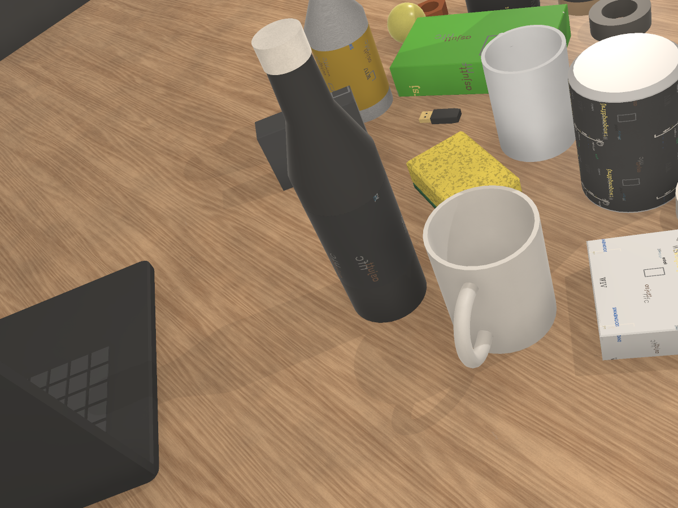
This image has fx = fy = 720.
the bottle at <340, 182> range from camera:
44.6cm
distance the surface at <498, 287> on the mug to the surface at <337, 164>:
12.3cm
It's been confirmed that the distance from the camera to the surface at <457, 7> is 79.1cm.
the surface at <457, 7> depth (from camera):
79.1cm
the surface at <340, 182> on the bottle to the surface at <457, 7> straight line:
44.5cm
